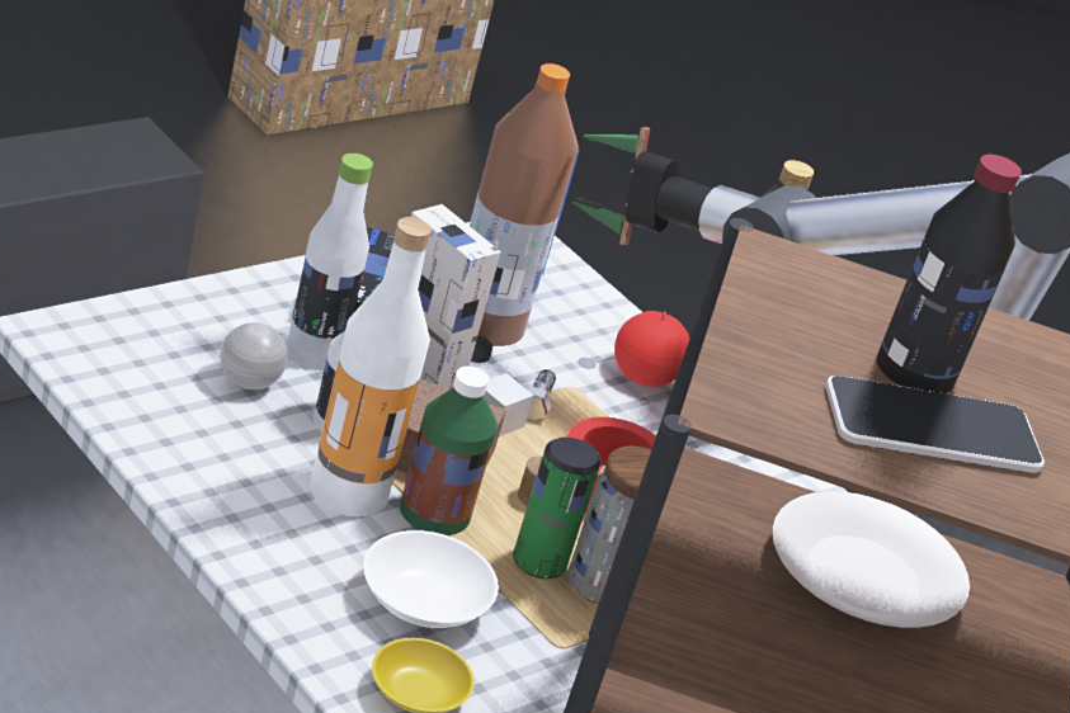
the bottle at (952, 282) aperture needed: 0.2 ft
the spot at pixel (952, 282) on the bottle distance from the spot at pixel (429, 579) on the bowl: 2.1 ft
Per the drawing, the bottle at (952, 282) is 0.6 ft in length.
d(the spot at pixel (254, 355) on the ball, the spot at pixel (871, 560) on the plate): 2.2 ft
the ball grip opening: 0.2 ft
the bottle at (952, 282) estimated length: 0.6 ft
